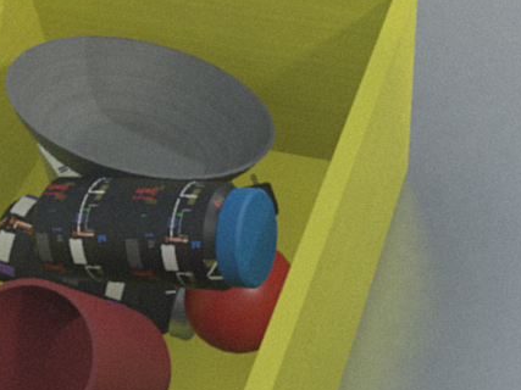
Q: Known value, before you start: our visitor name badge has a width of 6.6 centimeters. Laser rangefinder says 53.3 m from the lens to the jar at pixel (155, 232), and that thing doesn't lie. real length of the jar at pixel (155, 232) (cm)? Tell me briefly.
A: 13.9 centimeters.
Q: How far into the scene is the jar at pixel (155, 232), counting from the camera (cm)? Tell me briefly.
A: It looks closer to 53.3 centimeters, so I'd double-check that 53.3 m.
